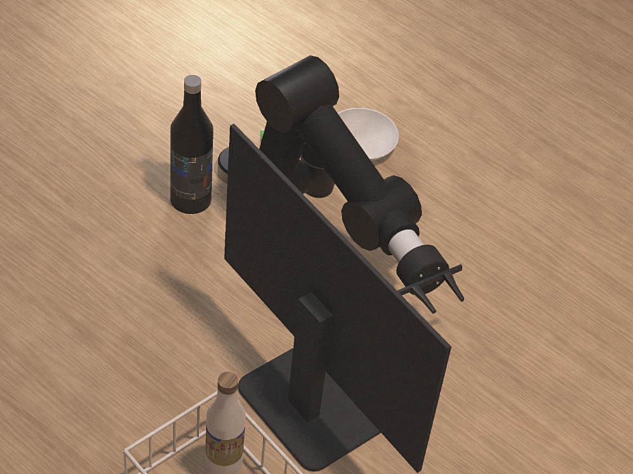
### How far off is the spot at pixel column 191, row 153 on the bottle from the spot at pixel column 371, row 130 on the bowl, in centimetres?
45cm

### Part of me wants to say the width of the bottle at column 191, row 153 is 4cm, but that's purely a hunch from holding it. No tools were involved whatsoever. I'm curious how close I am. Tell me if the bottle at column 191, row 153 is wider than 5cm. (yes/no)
Yes

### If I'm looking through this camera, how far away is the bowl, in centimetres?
281cm

